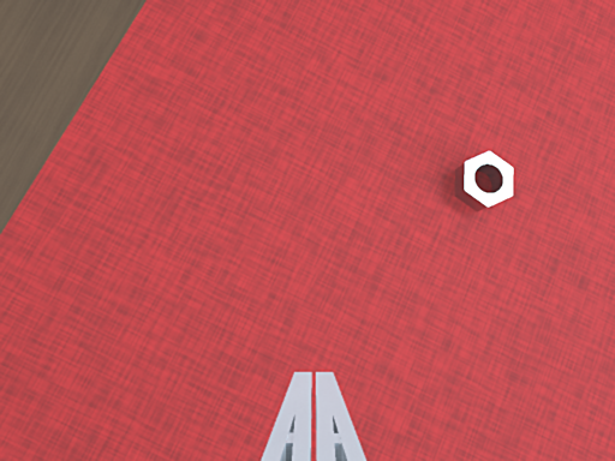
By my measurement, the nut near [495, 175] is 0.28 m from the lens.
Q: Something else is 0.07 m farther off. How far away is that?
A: 0.35 m
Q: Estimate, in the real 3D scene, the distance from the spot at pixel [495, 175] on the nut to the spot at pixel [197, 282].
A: 0.164 m
